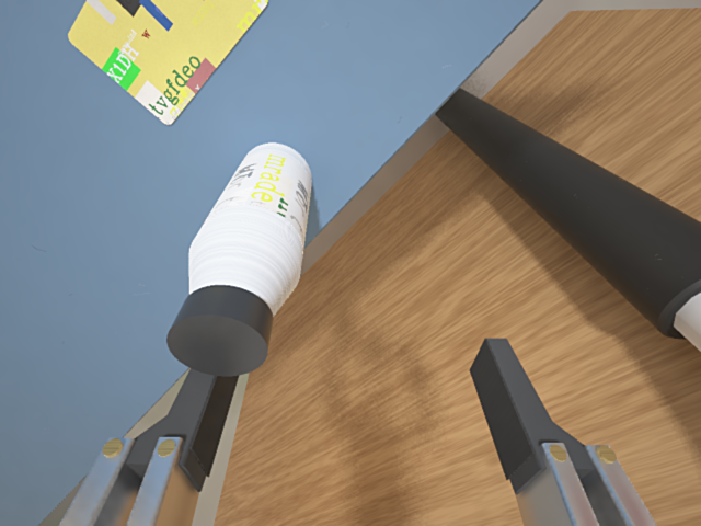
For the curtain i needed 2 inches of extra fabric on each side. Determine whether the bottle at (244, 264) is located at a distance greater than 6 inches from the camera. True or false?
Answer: False.
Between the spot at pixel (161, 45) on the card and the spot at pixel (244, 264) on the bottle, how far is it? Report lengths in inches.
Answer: 5 inches.
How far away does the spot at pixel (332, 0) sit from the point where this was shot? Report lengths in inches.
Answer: 6 inches.
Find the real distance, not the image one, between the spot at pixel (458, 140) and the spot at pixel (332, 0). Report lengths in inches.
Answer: 32 inches.
